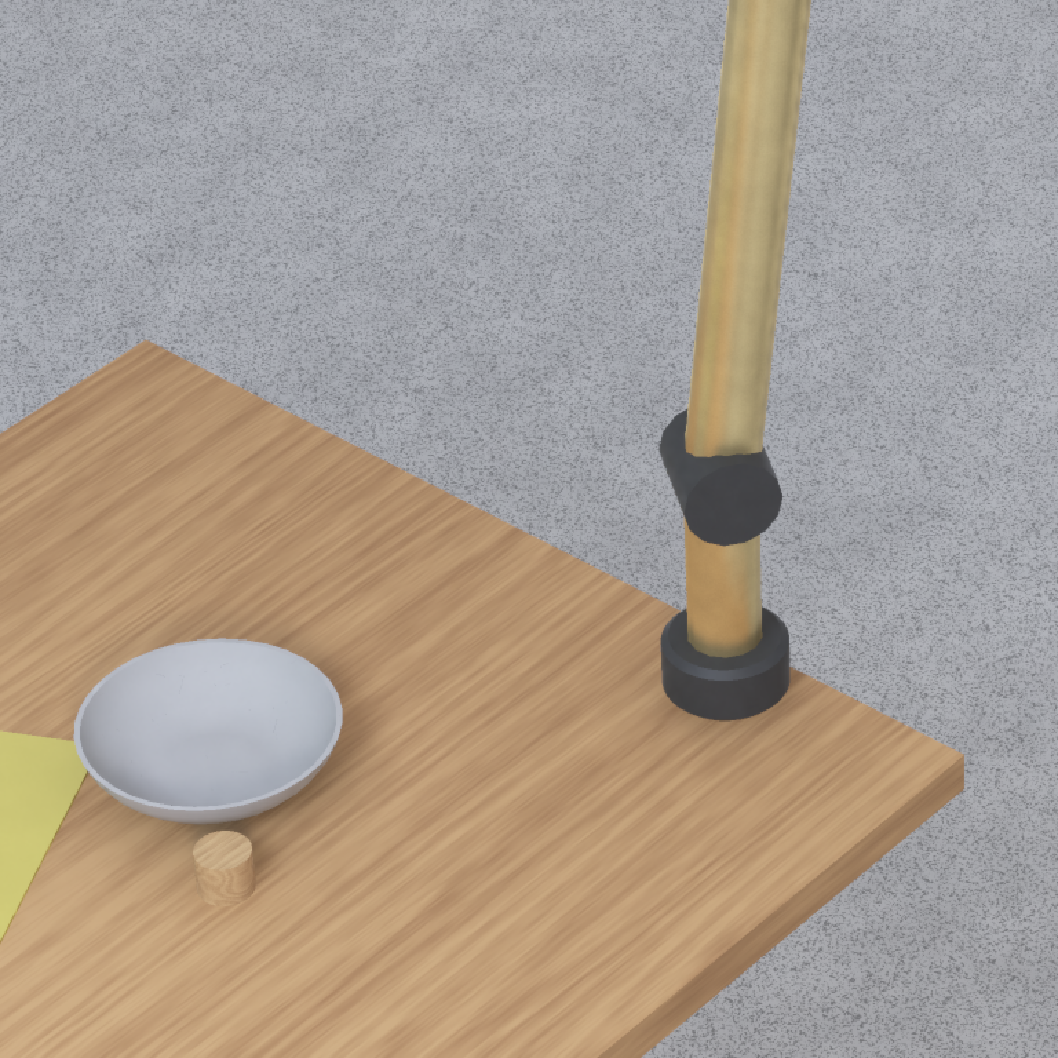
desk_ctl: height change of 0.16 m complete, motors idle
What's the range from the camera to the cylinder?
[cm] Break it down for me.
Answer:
Actual size ≈ 2.9 cm
Endpoints: (194, 871), (252, 865)
Apparent size = sqrt((252 - 194)^2 + (871 - 865)^2) = 58 px
Focal length ≈ 5170 px
Distance from the camera = focal length * actual size / apparent size = 5170 * 2.9 / 58 = 258.5 cm
